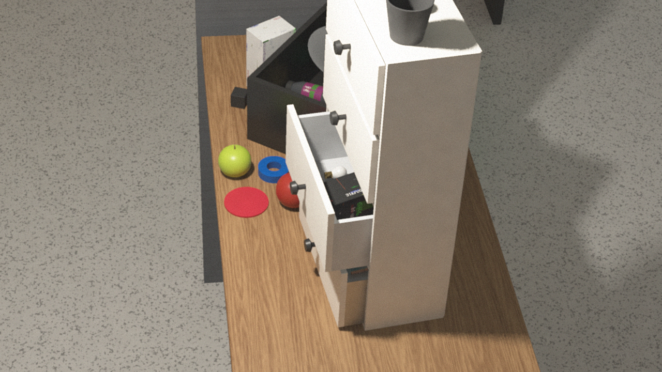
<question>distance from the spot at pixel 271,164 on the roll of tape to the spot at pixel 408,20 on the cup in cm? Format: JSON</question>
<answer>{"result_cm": 83}</answer>
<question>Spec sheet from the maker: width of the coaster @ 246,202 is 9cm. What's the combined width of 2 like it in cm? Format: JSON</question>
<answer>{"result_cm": 18}</answer>
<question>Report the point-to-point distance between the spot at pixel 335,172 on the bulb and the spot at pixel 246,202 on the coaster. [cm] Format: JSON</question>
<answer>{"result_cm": 27}</answer>
